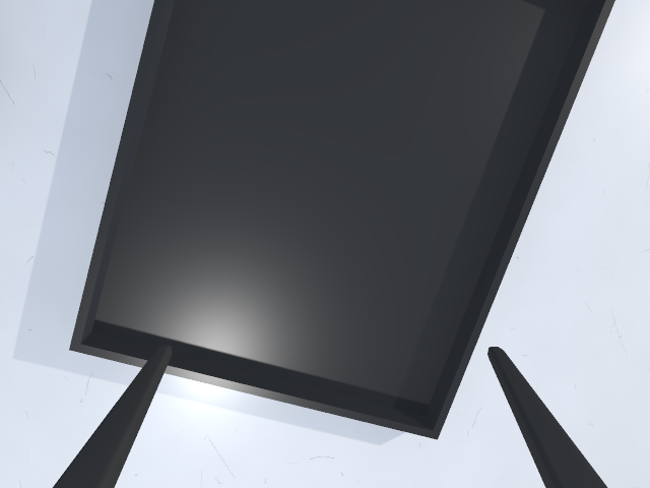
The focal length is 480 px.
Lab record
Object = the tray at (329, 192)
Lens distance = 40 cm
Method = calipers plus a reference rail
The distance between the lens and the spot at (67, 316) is 40.2 cm.
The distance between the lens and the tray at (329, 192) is 40 cm.
